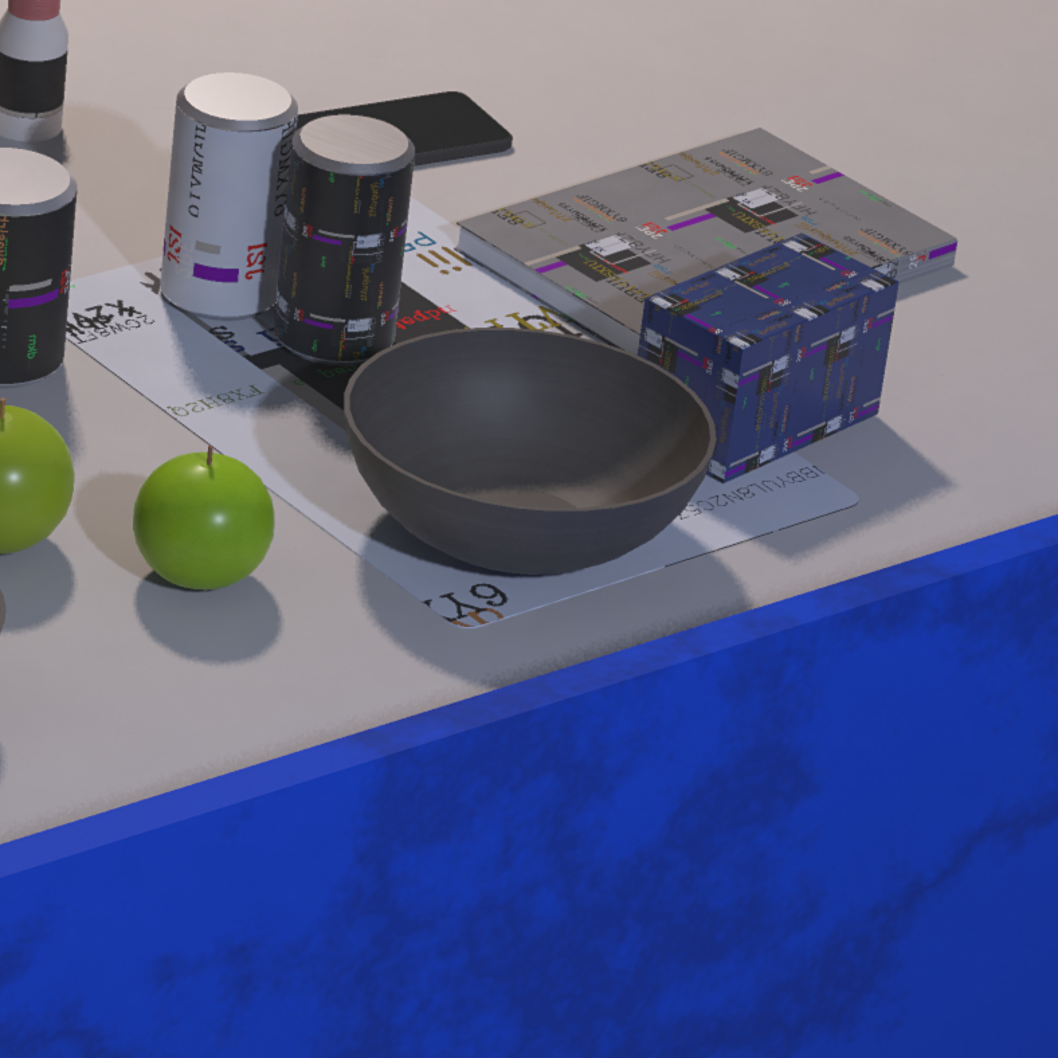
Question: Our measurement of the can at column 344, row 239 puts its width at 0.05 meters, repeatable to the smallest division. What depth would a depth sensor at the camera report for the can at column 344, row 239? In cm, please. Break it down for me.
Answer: Physical span ≈ 5.0 cm (your figure)
Endpoints: (283, 233), (404, 246)
Span in pixels = √((404 - 283)² + (246 - 233)²) = 122 px
Focal length ≈ 5770 px
Depth = focal length · physical span / span in pixels = 5770 · 5.0 / 122 = 236.5 cm
